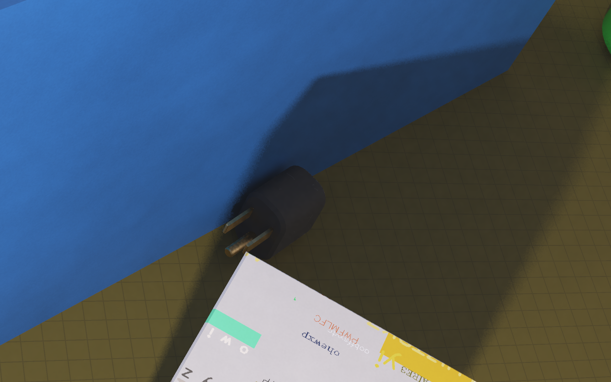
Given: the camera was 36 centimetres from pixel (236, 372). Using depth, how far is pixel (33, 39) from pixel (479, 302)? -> Approx. 28.7 centimetres.
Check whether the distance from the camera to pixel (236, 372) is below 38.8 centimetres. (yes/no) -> Yes.
